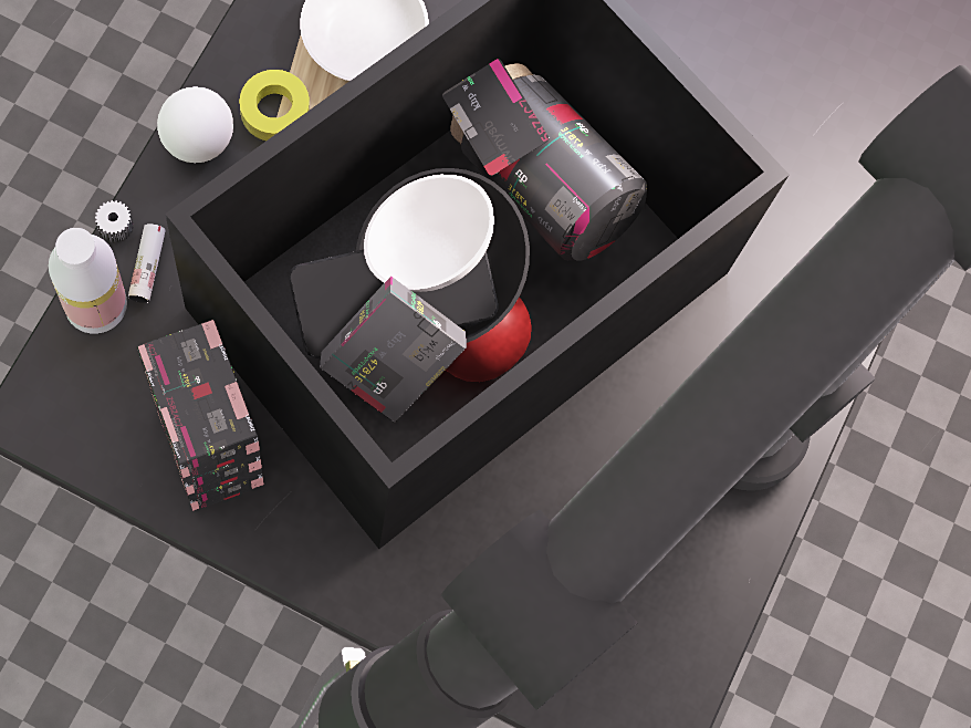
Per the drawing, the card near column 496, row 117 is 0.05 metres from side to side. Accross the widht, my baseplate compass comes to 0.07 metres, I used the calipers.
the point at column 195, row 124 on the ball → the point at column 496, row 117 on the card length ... 0.25 metres
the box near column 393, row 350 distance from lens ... 1.29 metres
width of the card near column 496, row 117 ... 0.05 metres
